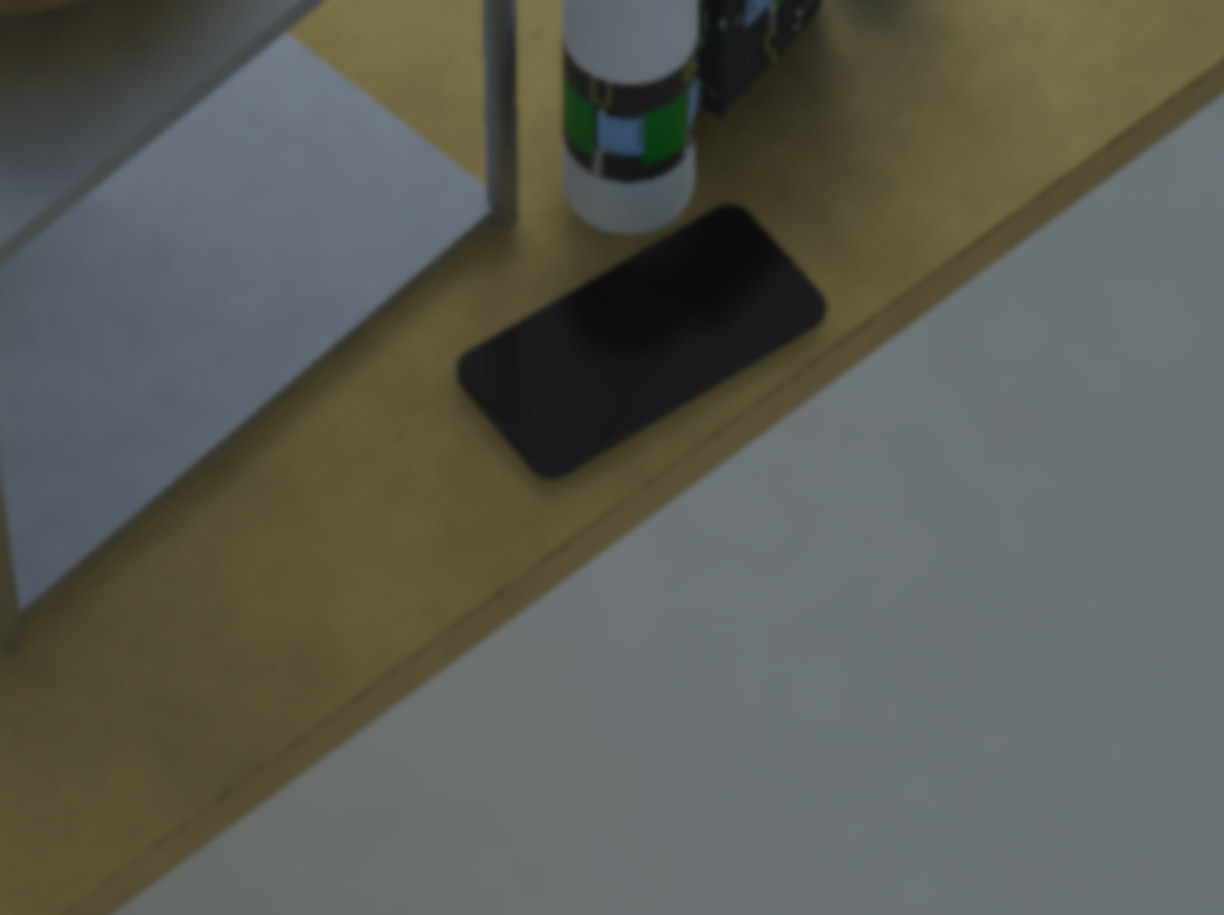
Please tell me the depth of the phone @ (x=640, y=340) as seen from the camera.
286 cm
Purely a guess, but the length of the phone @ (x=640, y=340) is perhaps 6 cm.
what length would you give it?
16 cm
